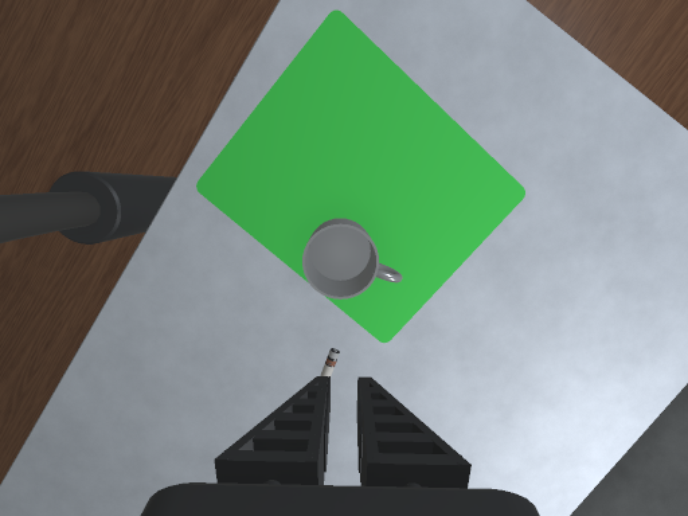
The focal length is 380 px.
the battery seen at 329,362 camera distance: 51 centimeters.
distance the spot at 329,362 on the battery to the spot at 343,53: 39.3 centimeters.
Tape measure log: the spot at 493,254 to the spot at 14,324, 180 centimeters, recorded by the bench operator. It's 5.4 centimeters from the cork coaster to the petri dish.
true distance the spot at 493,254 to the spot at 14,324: 180 centimeters.
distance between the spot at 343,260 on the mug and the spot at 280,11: 30.5 centimeters.
